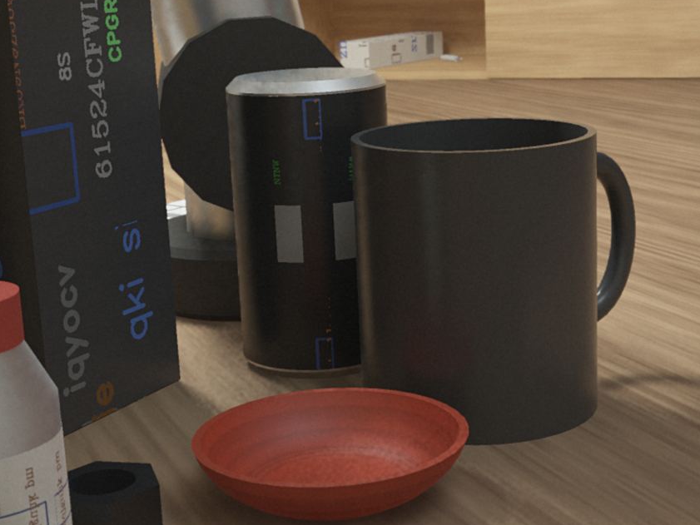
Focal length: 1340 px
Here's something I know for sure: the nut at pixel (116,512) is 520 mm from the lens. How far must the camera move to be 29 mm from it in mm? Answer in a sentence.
Going by the figure you gave, it's 491 mm.
